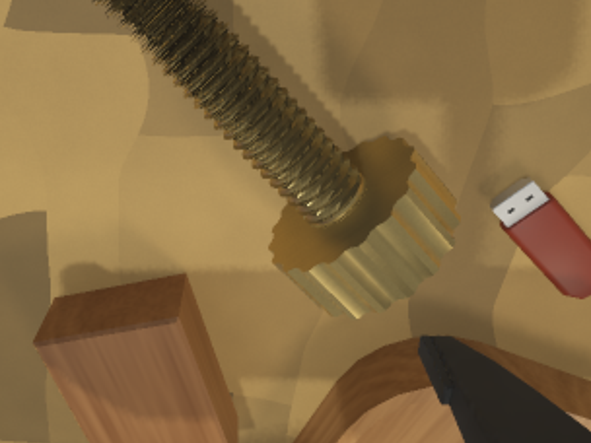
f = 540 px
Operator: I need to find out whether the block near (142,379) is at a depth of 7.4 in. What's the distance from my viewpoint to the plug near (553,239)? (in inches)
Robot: Around 7.1 in.
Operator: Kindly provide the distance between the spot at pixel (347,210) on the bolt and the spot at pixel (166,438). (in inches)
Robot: Close to 4.4 in.
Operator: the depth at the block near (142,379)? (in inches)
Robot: The depth is 6.9 in.
